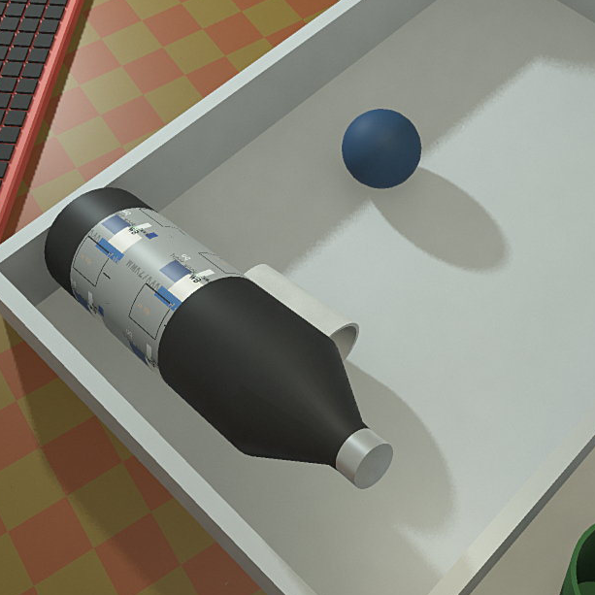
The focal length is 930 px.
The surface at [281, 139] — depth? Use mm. 824 millimetres.
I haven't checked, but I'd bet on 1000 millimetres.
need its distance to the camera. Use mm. 824 millimetres.
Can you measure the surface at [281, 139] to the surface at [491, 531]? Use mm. 402 millimetres.
